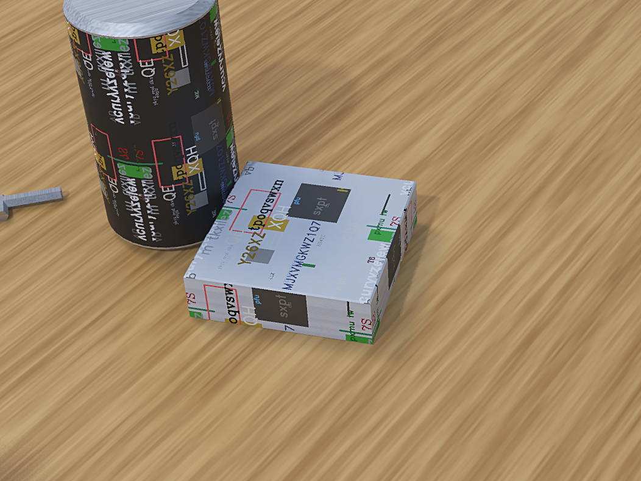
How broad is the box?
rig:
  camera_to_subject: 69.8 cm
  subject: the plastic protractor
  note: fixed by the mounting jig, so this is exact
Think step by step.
Distance ≈ 57.3 cm
Edges: (207, 234), (401, 264)
Size in the image = √((401 - 207)² + (264 - 234)²) = 196 px
Focal length ≈ 1270 px
Actual size = distance · size in the image / focal length = 57.3 · 196 / 1270 = 8.8 cm
